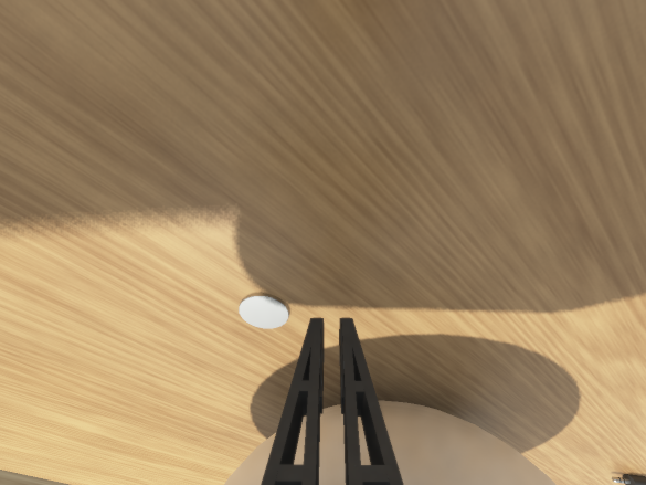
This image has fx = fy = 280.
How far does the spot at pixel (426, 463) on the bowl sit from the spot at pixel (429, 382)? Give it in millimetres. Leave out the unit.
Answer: 54
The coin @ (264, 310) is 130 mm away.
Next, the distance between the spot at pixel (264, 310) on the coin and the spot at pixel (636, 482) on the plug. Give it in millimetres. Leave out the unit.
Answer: 358
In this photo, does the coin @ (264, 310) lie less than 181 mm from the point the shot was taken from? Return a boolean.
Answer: True
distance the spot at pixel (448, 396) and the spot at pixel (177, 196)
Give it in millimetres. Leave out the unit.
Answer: 186
